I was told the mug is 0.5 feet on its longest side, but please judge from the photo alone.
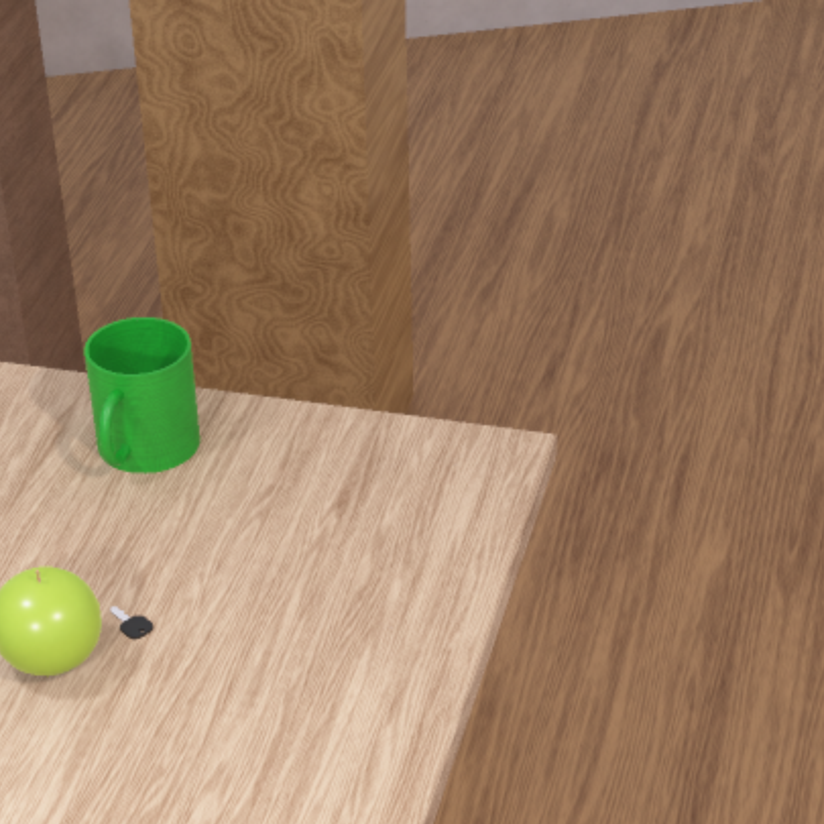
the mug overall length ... 0.4 feet
